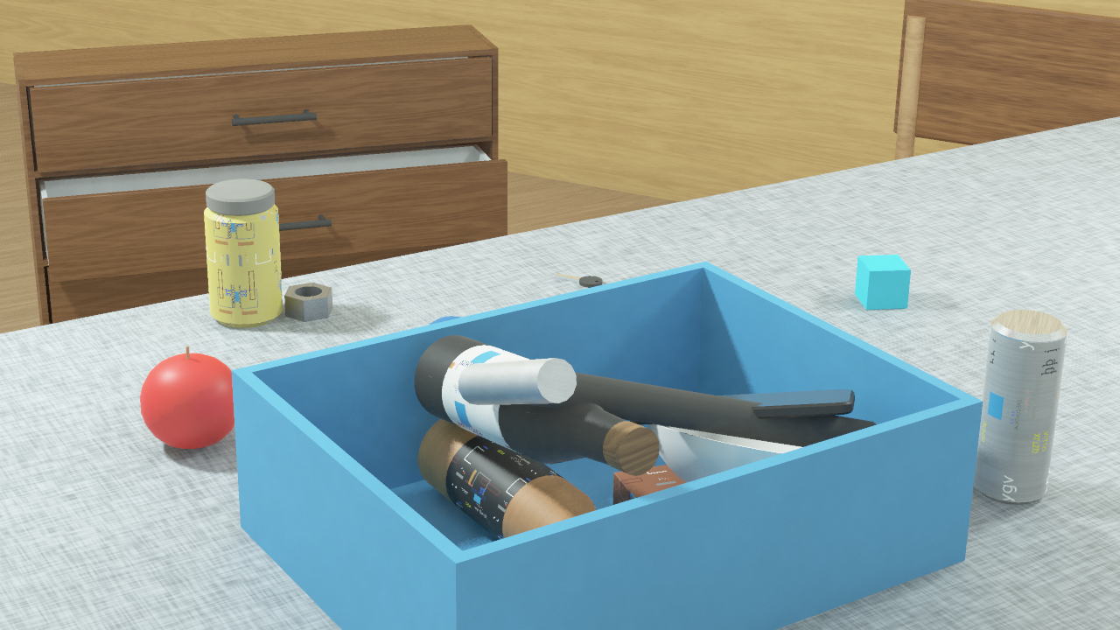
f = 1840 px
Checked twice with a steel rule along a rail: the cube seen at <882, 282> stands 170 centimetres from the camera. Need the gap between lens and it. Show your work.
Distance: about 170.0 cm, as given
There's nothing to calculate: the depth is 170.0 cm.
